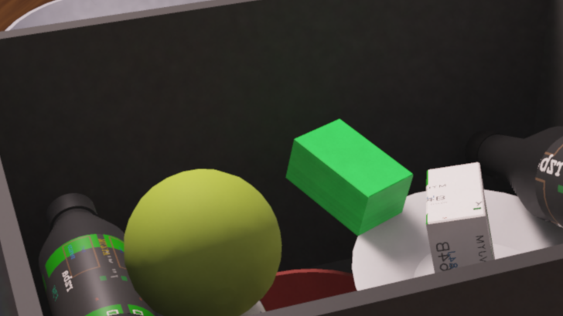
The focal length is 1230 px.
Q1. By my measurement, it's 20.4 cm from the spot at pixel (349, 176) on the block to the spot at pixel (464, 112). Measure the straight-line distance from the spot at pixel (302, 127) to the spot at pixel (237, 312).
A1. 27.9 cm.

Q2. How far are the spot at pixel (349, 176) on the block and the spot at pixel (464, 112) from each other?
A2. 20.4 cm.

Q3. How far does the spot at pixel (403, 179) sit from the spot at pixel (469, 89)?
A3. 17.7 cm.

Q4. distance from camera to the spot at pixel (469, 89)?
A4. 106.4 cm.

